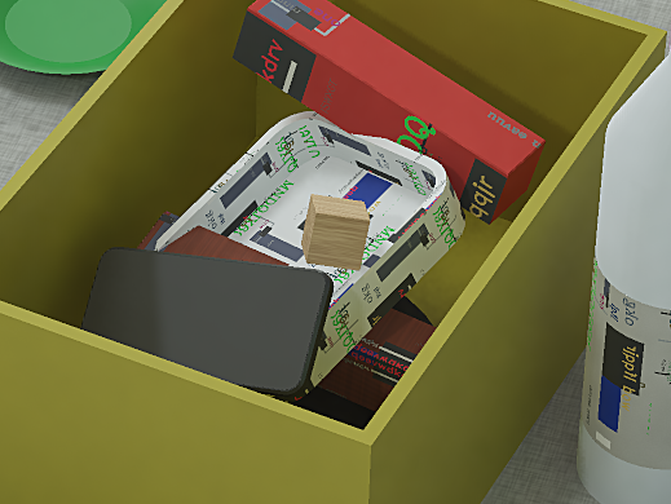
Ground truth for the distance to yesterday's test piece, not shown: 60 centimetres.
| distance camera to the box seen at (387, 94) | 224 centimetres |
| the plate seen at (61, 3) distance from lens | 256 centimetres |
